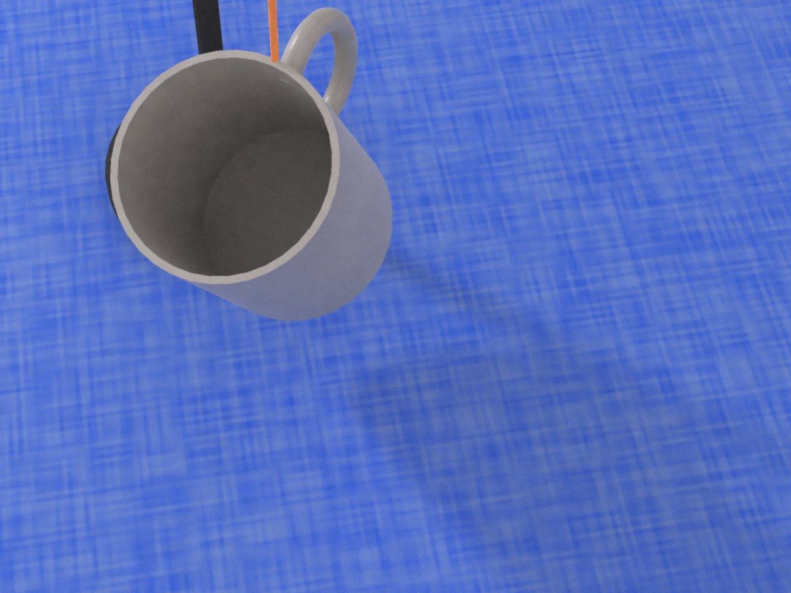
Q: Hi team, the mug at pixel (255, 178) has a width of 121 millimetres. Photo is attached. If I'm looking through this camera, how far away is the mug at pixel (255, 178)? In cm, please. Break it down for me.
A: Real size = 12.1 cm (as stated)
Endpoints: (114, 205), (366, 153)
Size in pixels = sqrt((366 - 114)^2 + (205 - 153)^2) = 257 px
Focal length: about 1370 px
Depth = focal length * real size / size in pixels = 1370 * 12.1 / 257 = 64.5 cm
